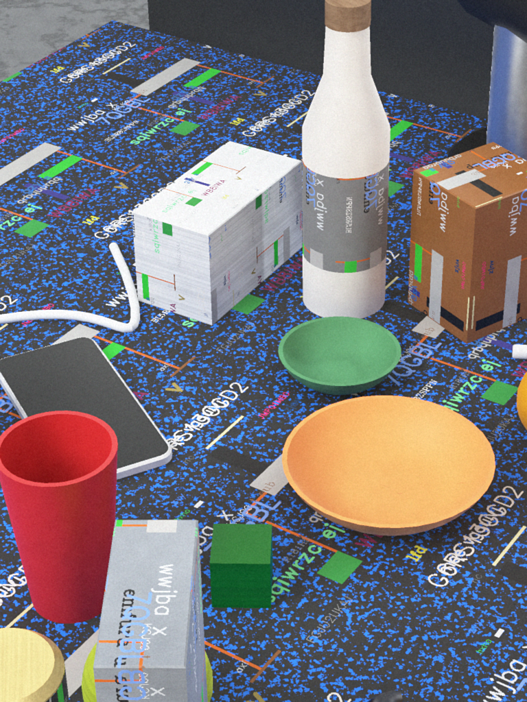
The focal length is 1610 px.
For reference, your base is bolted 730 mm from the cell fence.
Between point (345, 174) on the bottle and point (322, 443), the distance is 194 mm.
